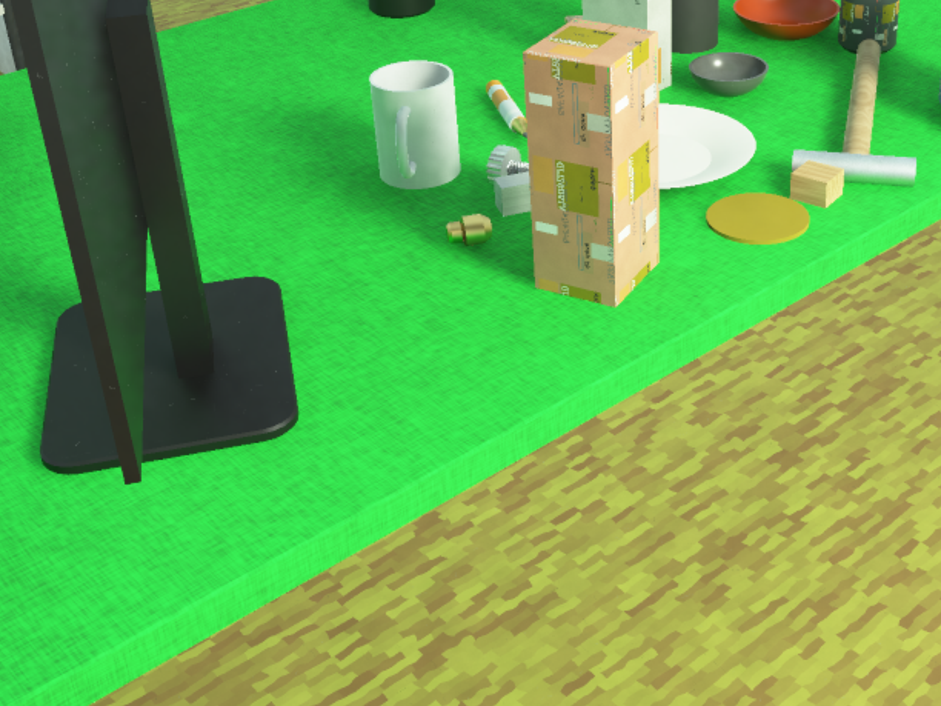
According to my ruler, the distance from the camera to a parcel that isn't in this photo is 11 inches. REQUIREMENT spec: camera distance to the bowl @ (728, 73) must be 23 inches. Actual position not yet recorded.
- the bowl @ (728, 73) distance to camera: 58.7 inches
